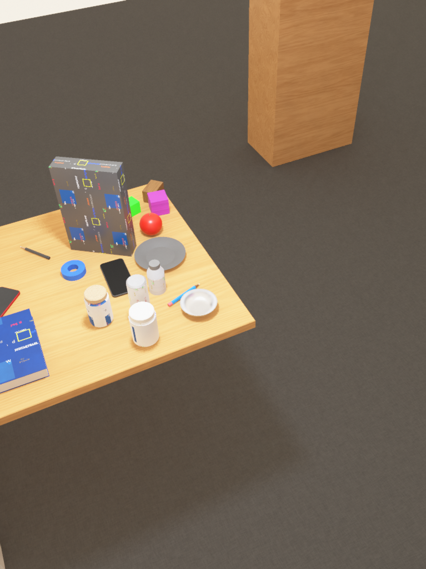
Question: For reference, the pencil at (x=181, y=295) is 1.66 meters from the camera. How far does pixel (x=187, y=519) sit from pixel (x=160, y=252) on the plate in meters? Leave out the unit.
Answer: 0.92

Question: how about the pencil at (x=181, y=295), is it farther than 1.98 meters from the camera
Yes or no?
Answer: no

